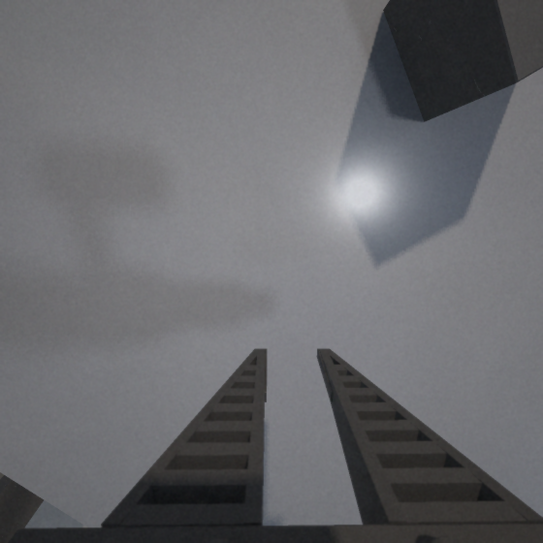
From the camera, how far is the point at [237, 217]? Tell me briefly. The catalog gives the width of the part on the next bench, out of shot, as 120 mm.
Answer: Roughly 163 mm from the viewpoint.
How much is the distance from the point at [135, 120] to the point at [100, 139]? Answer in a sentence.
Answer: I get 22 mm.
